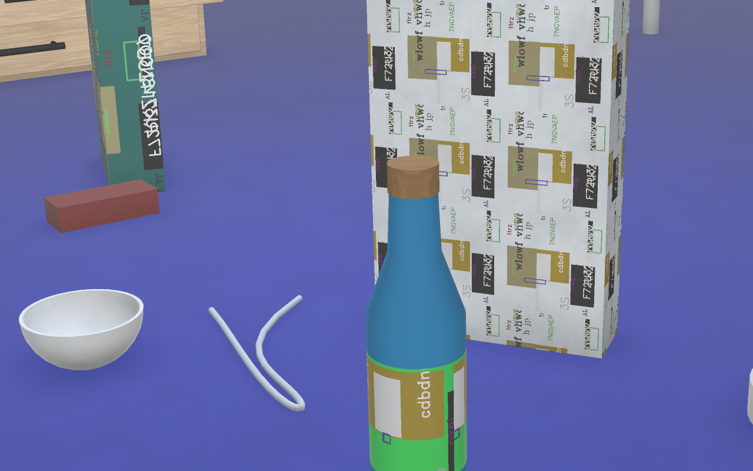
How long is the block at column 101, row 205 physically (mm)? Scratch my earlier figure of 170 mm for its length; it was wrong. 119mm
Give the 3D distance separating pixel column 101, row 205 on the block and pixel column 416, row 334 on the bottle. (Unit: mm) 703mm
